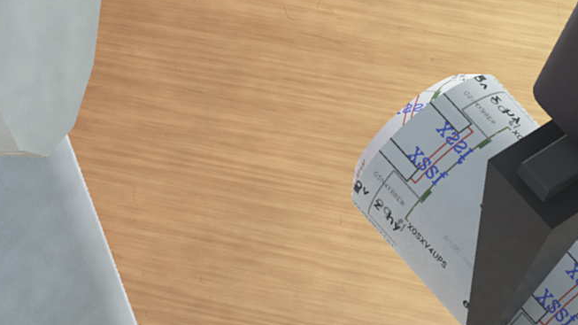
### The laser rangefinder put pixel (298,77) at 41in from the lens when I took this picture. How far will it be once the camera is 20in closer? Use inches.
That would be 21in.

